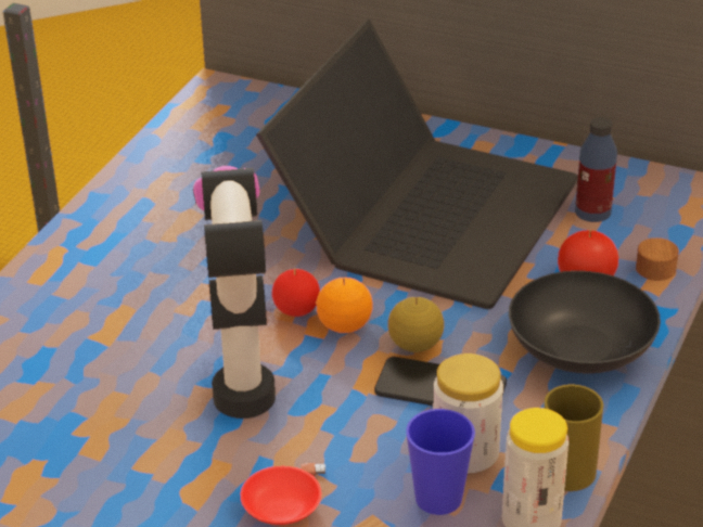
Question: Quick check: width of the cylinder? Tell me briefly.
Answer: Measured across, the cylinder comes to 5cm.

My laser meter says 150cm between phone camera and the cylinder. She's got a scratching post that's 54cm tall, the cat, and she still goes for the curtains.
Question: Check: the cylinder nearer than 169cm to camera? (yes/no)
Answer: Yes.

